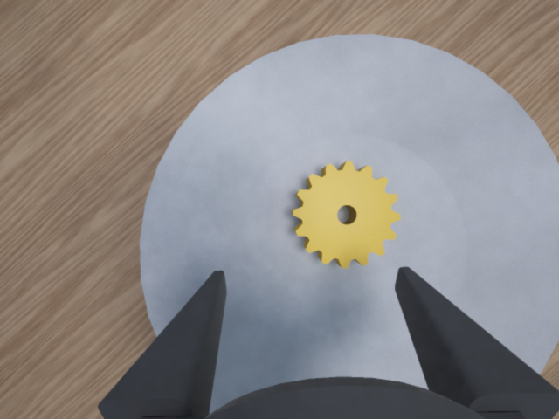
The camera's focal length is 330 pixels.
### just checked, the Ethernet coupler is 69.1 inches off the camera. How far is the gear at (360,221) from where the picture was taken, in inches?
6.7

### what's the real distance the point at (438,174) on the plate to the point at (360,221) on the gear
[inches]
2.3

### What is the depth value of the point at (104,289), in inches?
7.6

